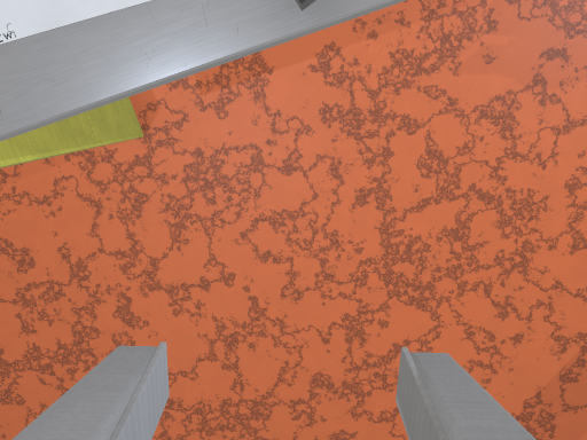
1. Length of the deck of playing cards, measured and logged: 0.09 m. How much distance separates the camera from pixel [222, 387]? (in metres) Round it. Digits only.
1.31
